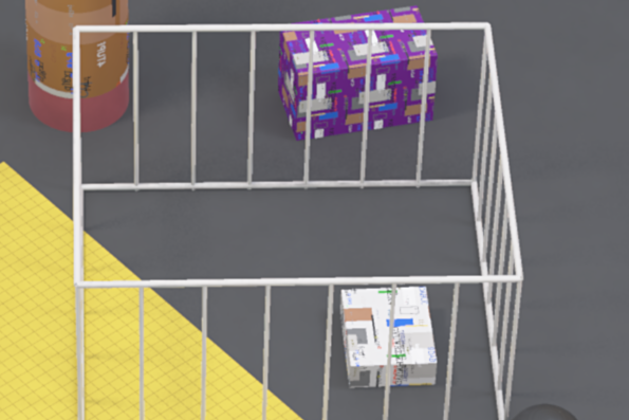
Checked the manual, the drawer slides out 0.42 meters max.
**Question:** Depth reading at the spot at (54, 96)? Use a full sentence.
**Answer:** The spot at (54, 96) sits 3.09 meters from the camera.

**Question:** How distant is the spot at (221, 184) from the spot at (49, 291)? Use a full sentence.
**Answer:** As the crow flies, the spot at (49, 291) to the spot at (221, 184) is 0.19 meters.

